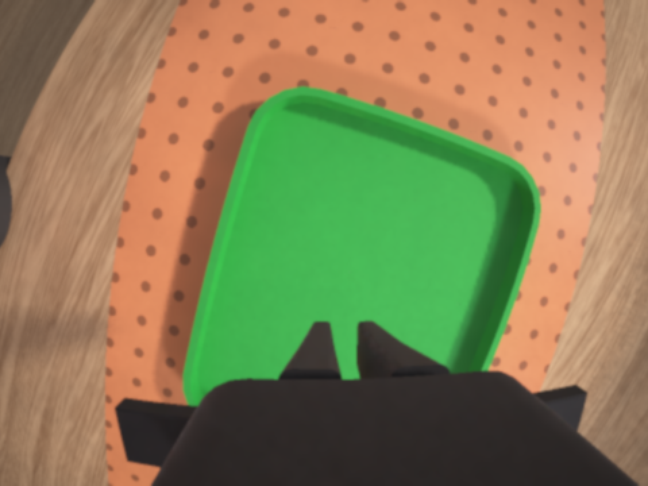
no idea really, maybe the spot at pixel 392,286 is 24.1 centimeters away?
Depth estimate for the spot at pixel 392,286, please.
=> The range from the camera to the spot at pixel 392,286 is 23.6 centimeters.
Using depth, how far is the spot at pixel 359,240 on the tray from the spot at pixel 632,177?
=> Straight-line distance, the spot at pixel 359,240 on the tray to the spot at pixel 632,177: 23.6 centimeters.
